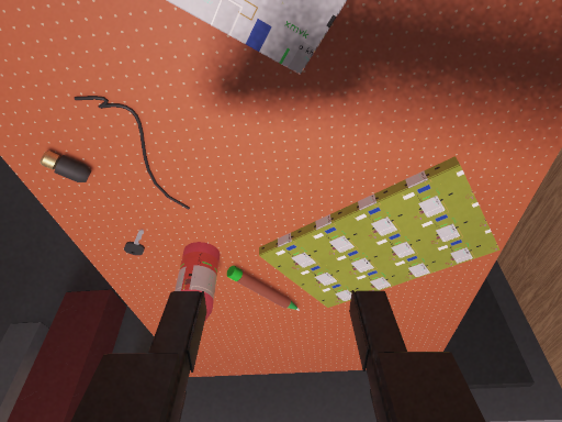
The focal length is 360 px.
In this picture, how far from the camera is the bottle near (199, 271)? roughly 41.7 cm
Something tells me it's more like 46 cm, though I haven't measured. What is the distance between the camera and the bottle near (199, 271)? roughly 41.7 cm
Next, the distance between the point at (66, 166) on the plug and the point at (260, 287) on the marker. roughly 28 cm
